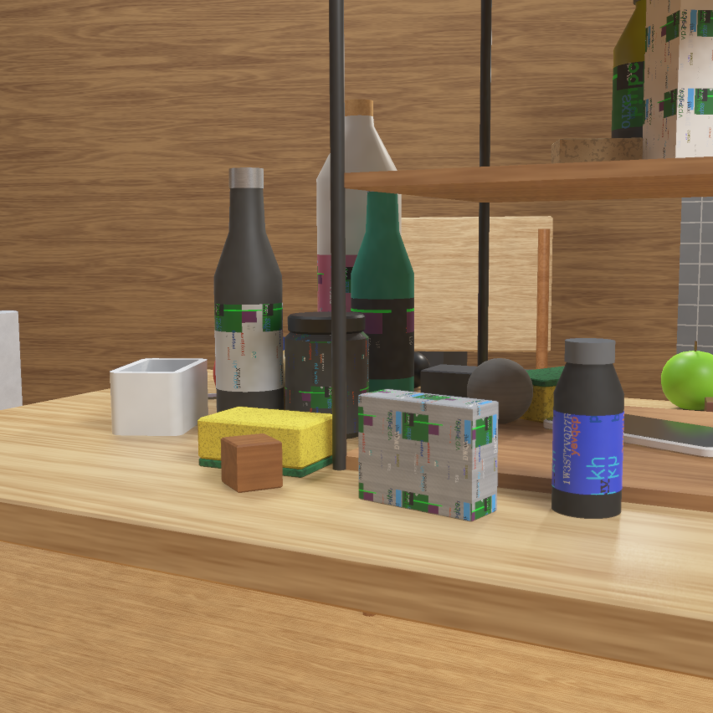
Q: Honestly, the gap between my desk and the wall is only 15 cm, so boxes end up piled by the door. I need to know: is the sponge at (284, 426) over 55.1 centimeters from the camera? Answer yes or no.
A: yes
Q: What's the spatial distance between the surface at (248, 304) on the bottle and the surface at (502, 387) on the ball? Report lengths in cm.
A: around 22.6 centimeters
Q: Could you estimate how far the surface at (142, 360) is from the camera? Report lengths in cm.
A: around 92.1 centimeters
